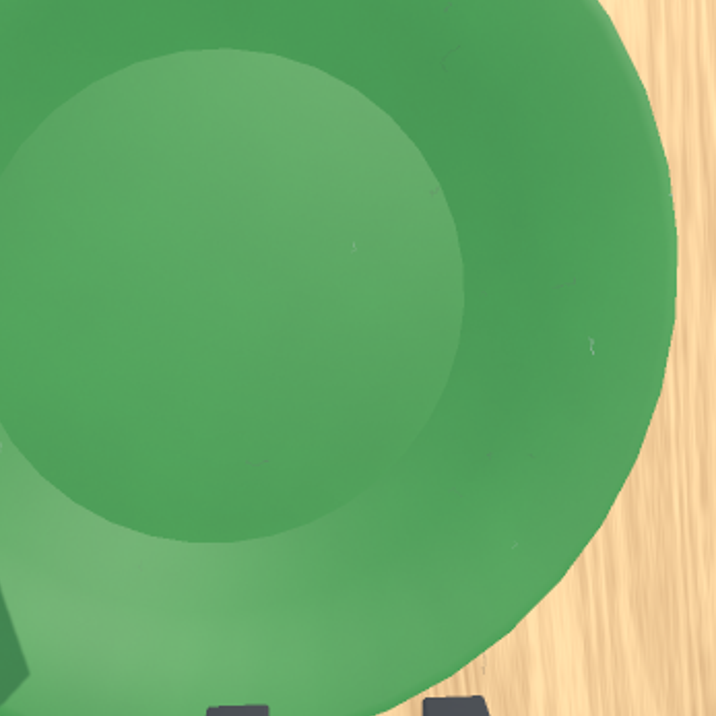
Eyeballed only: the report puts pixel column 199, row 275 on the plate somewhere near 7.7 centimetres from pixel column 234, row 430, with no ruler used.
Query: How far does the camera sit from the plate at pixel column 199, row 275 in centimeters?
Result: 21.1 cm.
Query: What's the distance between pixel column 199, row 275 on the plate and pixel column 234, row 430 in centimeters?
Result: 3.4 cm.
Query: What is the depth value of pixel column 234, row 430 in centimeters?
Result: 22.1 cm.
